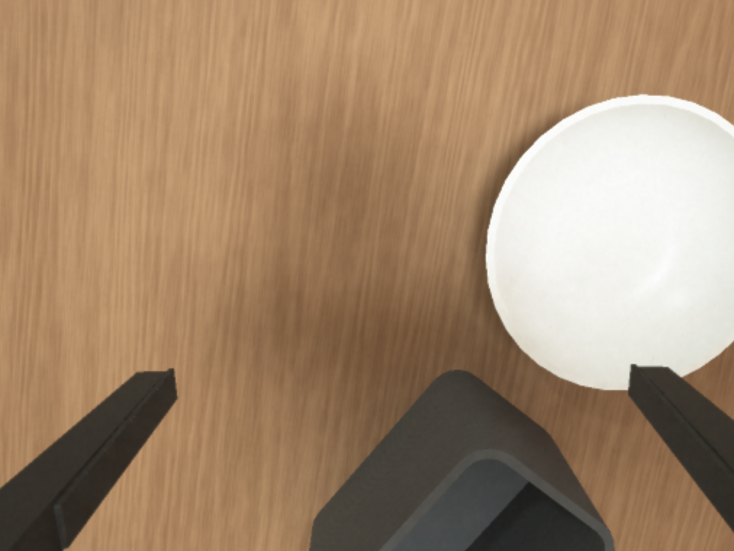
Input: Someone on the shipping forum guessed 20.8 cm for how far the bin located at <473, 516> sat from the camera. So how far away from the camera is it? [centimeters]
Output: 28.7 cm
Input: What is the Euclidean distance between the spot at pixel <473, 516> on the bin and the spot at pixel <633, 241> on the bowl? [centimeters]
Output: 15.1 cm
